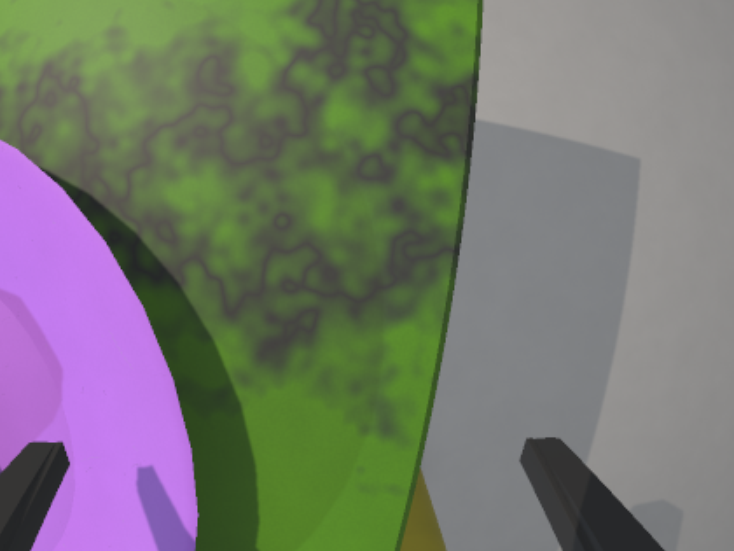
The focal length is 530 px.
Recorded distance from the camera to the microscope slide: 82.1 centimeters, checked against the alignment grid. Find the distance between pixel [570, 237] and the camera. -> approx. 82.6 centimeters
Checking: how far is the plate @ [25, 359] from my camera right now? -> approx. 12.3 centimeters
